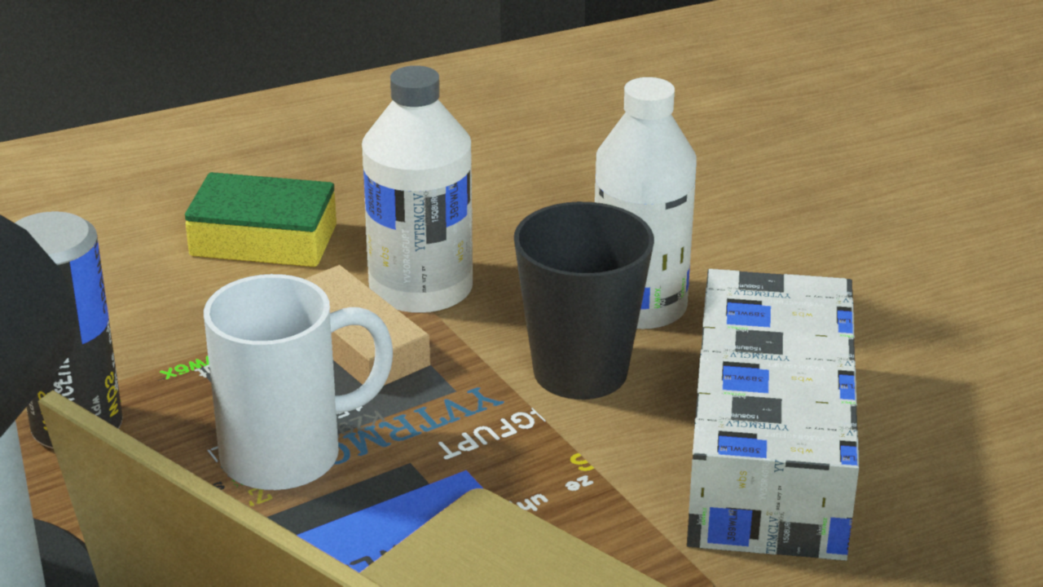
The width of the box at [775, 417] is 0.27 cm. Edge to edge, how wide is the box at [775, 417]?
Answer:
0.27 cm can't be right. It looks like about 8.5 cm.
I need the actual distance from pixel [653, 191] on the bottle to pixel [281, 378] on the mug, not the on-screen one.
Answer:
26.6 cm
